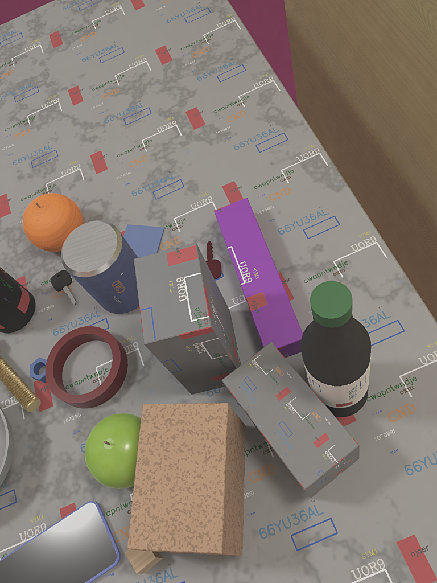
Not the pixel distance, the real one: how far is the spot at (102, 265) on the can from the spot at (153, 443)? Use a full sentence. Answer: The vector from the spot at (102, 265) on the can to the spot at (153, 443) has a length of 0.203m.
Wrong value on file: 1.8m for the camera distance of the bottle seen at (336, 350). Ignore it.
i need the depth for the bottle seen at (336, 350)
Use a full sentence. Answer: The camera is separated from the bottle seen at (336, 350) by 0.441m.
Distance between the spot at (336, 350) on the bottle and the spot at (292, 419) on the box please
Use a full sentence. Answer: Going straight from the spot at (336, 350) on the bottle to the spot at (292, 419) on the box covers 0.113m.
